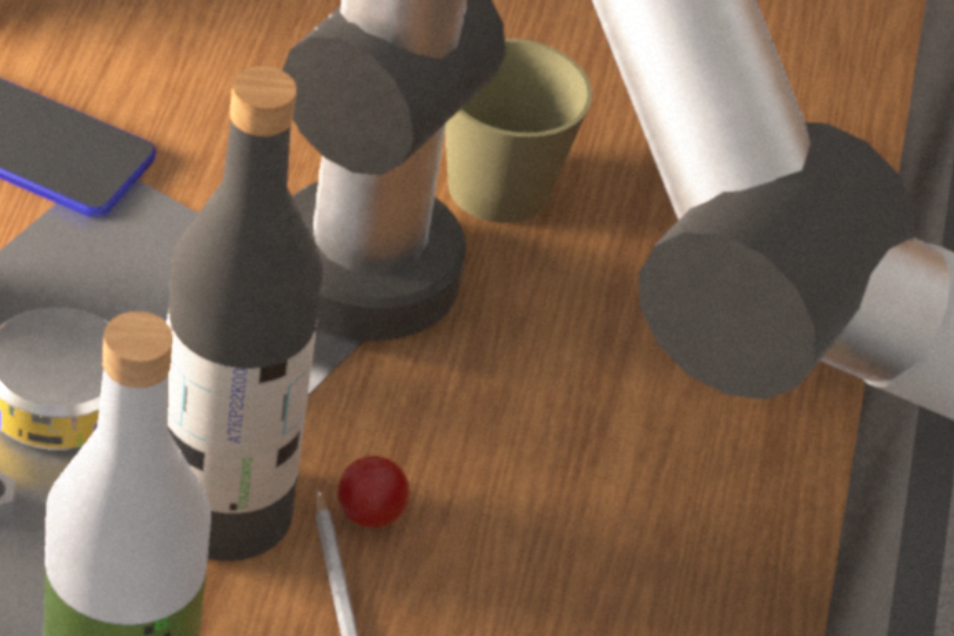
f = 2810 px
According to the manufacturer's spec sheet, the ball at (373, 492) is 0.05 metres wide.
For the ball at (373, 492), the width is 0.05 metres.
